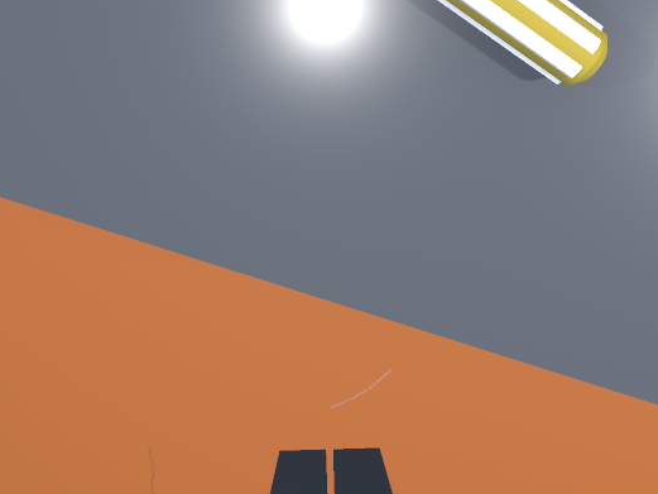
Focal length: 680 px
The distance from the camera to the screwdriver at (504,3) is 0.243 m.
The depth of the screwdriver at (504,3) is 0.243 m.
